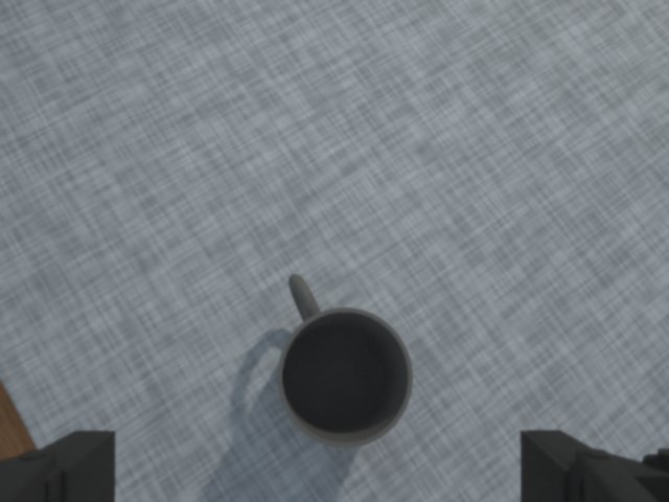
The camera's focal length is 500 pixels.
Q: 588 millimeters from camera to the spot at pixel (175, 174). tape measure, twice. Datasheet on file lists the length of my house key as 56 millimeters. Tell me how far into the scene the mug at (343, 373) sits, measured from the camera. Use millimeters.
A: 546
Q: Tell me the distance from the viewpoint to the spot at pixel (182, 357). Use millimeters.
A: 539
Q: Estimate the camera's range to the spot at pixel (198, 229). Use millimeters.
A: 575
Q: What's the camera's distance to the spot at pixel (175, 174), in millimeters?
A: 588
